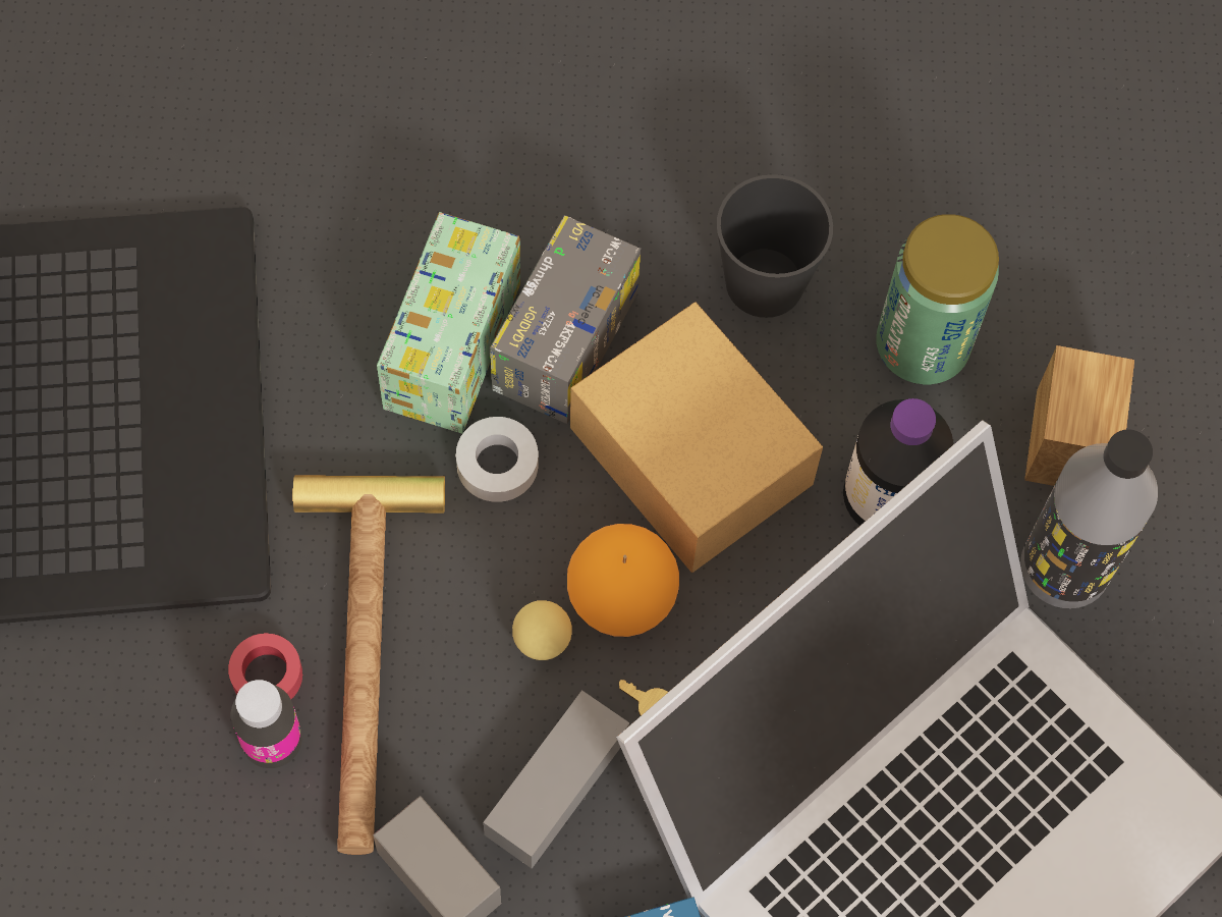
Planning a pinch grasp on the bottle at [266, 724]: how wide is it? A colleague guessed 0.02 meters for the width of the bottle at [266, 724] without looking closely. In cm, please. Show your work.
Depth ≈ 165.9 cm
Opposite edges: (236, 734), (294, 713)
Size in the image = √((294 − 236)² + (734 − 713)²) = 62 px
Focal length ≈ 2420 px
Real size = depth × size in the image ÷ focal length = 165.9 × 62 ÷ 2420 = 4.3 cm
